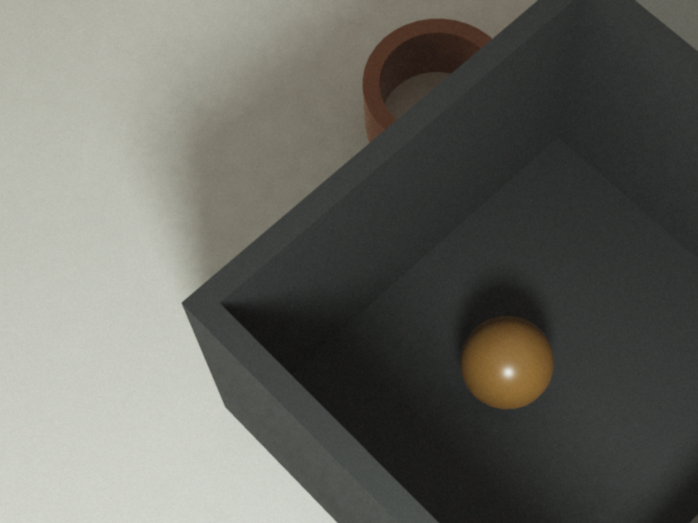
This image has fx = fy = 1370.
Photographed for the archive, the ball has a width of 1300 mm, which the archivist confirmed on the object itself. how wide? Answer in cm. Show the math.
1300 mm can't be right, so I'll go by the picture.
Depth ~ 81.7 cm
Edge pixels: (460, 362), (553, 362)
Size in the image = 553 - 460 = 93 px
True size = depth * size in the image / focal length = 81.7 * 93 / 1370 = 5.5 cm
